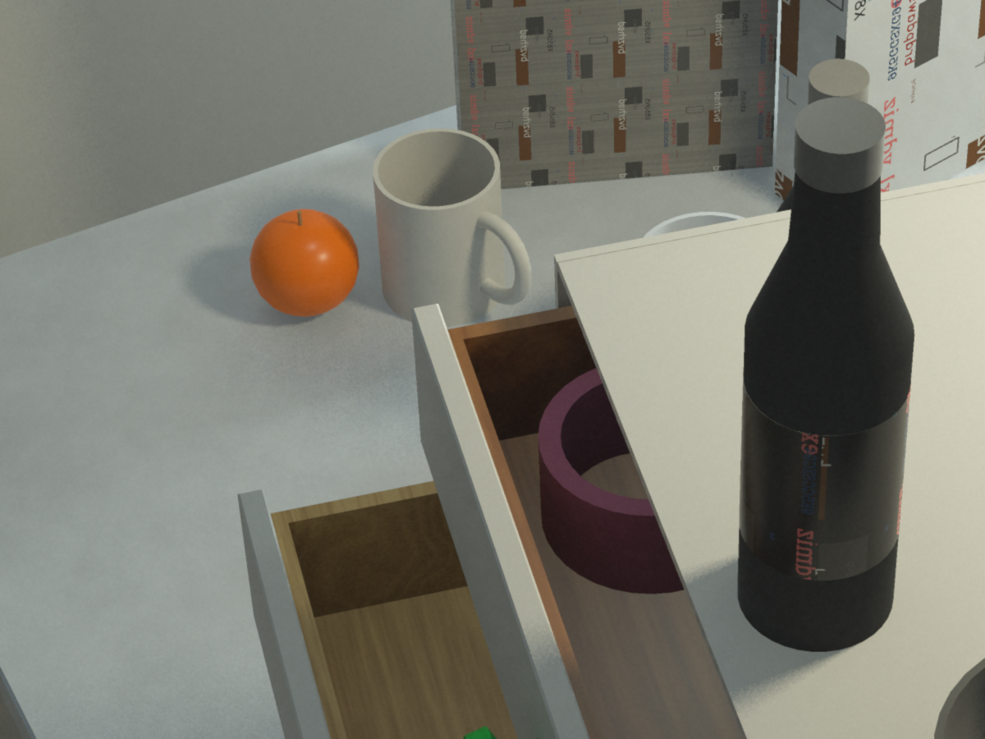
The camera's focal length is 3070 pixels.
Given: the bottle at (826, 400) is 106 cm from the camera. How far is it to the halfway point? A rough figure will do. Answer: 53 cm
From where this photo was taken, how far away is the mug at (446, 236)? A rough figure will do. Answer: 178 cm
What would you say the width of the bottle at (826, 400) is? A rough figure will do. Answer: 6 cm
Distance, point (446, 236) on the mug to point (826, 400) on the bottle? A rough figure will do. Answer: 74 cm
